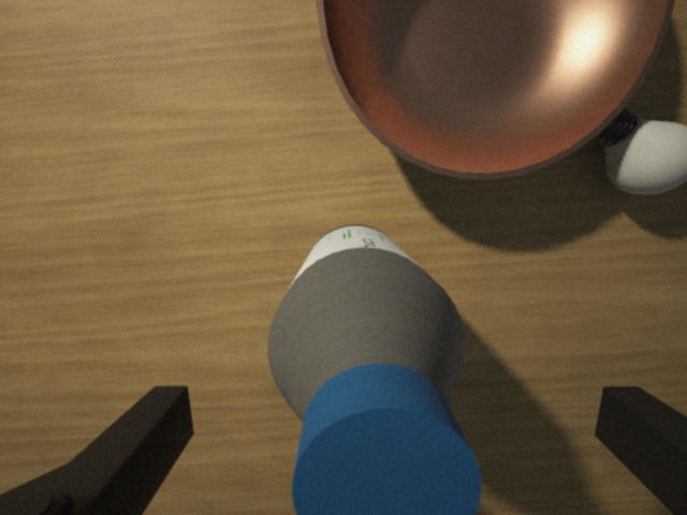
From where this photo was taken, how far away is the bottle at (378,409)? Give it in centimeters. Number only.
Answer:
4.7
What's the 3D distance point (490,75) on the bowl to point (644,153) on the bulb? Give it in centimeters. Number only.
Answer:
8.5
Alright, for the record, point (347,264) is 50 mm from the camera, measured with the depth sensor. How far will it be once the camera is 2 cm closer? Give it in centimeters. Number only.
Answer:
3
